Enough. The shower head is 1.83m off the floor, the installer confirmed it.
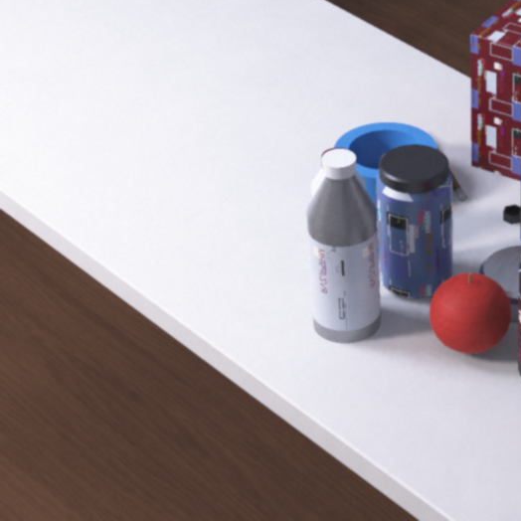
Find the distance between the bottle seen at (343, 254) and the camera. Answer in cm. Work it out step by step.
Real size ≈ 6.3 cm
Edges: (308, 248), (377, 244)
Size in the image = sqrt((377 - 308)^2 + (248 - 244)^2) = 69 px
Focal length ≈ 2010 px
Depth = focal length * real size / size in the image = 2010 * 6.3 / 69 = 183.5 cm
